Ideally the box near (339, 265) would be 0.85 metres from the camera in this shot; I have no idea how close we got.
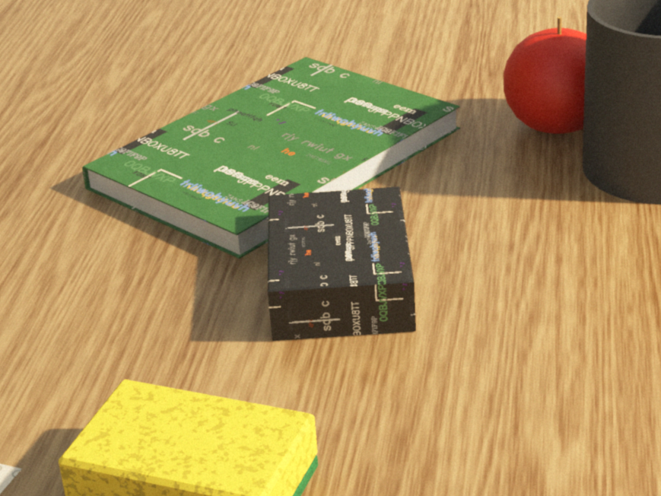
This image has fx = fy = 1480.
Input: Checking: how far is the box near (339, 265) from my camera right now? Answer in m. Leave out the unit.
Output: 0.706
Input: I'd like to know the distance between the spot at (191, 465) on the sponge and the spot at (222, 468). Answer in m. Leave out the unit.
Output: 0.013
